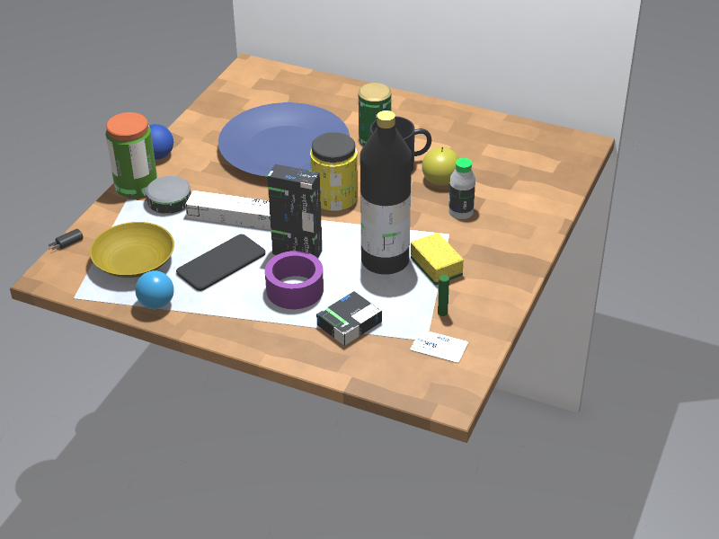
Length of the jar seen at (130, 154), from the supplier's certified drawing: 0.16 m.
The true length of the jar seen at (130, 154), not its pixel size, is 0.16 m.
